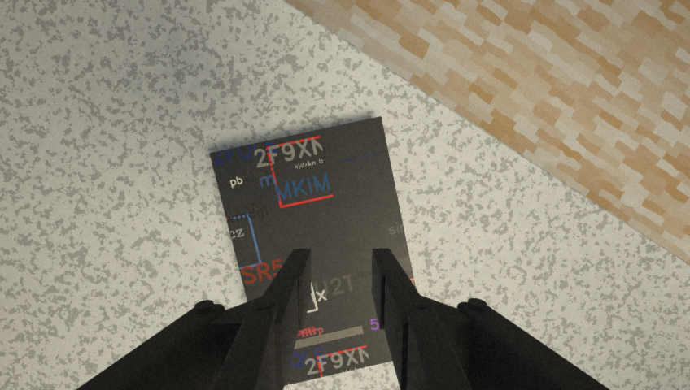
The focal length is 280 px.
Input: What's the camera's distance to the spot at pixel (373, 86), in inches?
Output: 8.5
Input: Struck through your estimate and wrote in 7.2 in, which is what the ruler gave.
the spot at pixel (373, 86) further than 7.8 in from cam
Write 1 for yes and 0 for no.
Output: 0
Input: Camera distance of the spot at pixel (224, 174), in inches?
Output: 6.9
